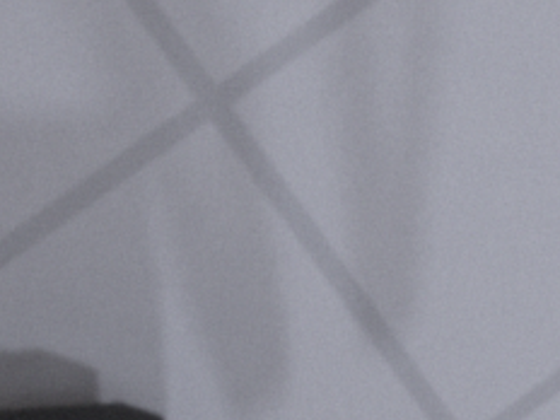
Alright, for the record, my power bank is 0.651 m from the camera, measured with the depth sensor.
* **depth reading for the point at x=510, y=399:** 0.143 m
